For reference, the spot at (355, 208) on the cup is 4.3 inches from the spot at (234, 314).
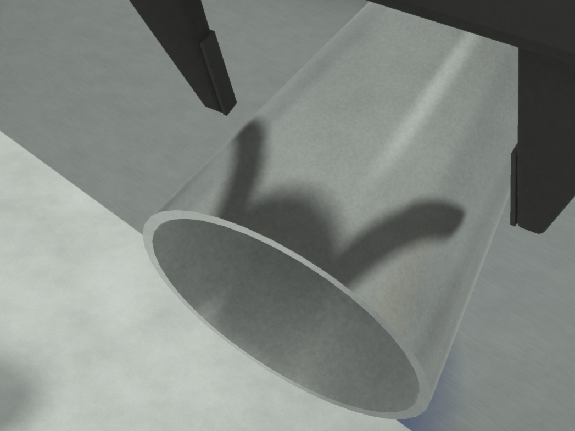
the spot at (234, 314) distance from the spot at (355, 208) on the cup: 4.3 inches
